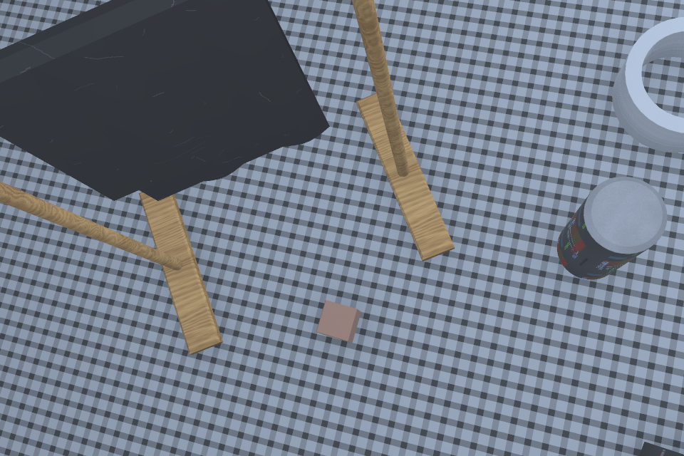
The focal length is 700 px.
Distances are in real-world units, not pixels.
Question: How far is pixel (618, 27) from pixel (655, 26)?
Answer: 5.7 centimeters

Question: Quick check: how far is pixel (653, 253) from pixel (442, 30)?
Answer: 27.4 centimeters

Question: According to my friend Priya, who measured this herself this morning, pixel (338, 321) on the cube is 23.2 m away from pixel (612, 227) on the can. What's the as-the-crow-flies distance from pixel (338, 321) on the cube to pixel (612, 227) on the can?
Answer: That 23.2 m doesn't fit this picture. I'd estimate 23.2 centimeters.

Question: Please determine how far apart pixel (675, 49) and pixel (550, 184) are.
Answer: 15.8 centimeters

